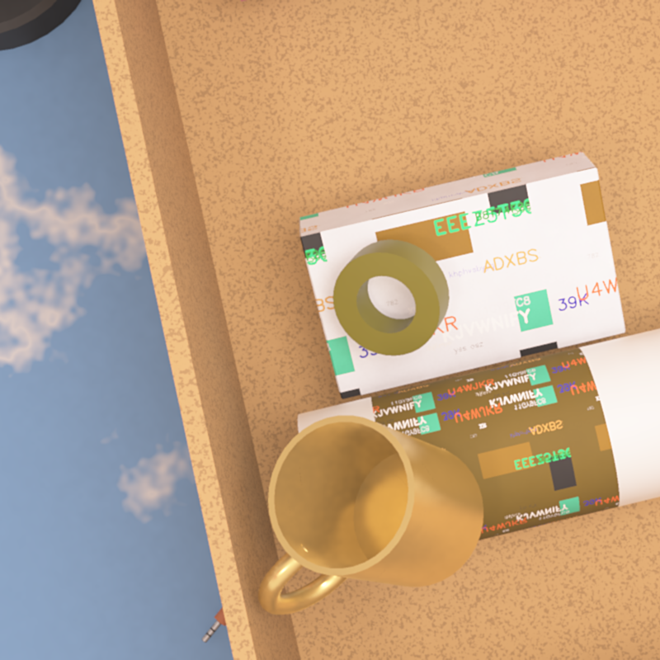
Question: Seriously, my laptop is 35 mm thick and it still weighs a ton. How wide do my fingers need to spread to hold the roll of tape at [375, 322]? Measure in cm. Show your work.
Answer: Distance ≈ 75.5 cm
Edge pixels: (349, 262), (433, 332)
Span in pixels = √((433 - 349)² + (332 - 262)²) = 109 px
Focal length ≈ 1470 px
Real span = distance · span in pixels / focal length = 75.5 · 109 / 1470 = 5.6 cm
